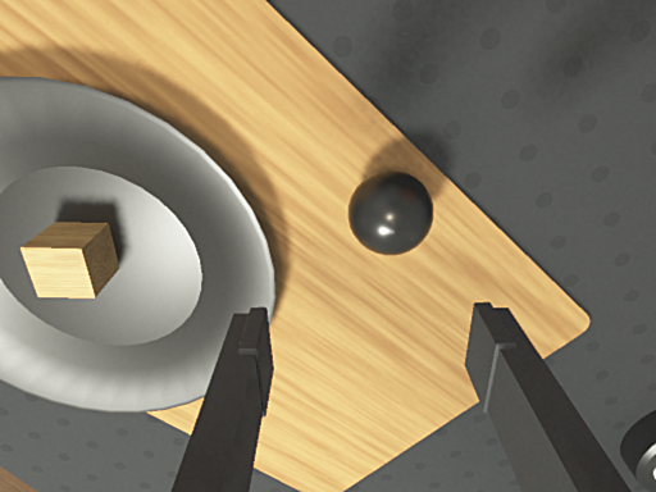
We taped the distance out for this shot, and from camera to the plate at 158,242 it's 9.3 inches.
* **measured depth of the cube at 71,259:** 8.1 inches
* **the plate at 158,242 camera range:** 9.3 inches
